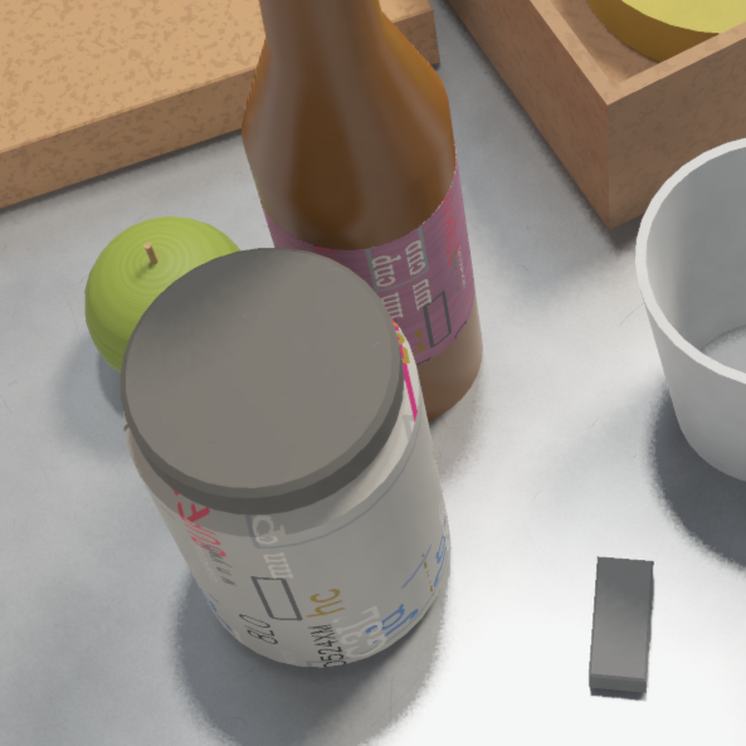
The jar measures 0.08 m across.
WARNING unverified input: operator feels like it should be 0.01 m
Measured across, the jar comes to 0.08 m.
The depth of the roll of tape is 0.67 m.
